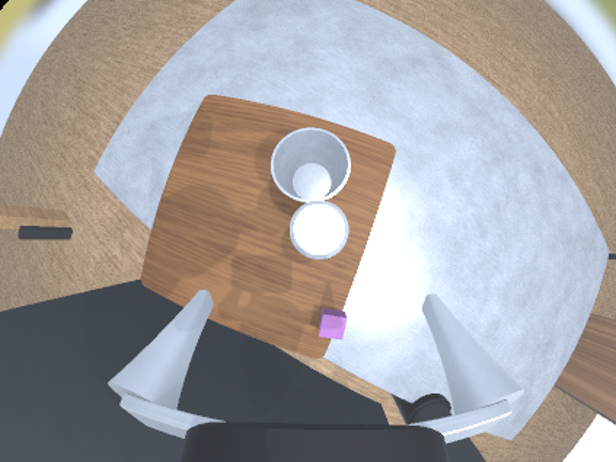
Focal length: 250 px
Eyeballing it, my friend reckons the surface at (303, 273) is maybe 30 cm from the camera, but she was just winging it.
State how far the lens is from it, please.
I'd estimate 34.6 cm.
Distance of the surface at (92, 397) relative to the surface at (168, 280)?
Approximately 32.3 cm.
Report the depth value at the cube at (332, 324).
That's 31 cm.
